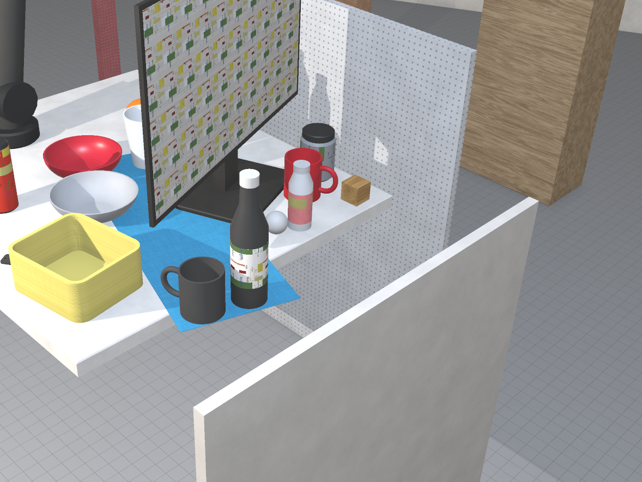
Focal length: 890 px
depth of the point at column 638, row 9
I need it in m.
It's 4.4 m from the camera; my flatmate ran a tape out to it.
4.4 m
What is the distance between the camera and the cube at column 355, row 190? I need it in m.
1.6 m
